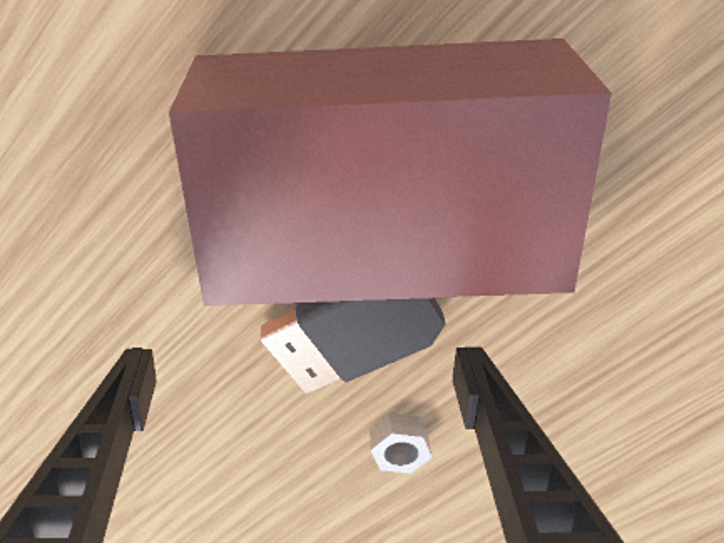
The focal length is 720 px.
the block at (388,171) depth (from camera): 13.4 cm
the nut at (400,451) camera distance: 22.1 cm
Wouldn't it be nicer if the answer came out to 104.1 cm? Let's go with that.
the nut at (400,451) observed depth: 22.1 cm
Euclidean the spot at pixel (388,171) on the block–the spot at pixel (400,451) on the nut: 11.4 cm
